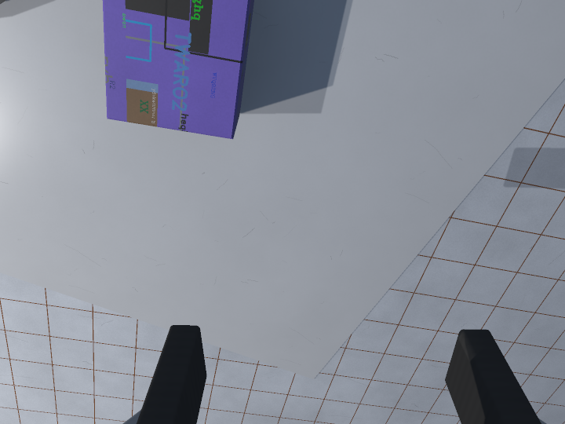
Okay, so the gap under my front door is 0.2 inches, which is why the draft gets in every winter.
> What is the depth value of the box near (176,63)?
6.2 inches
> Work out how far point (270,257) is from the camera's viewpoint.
9.9 inches
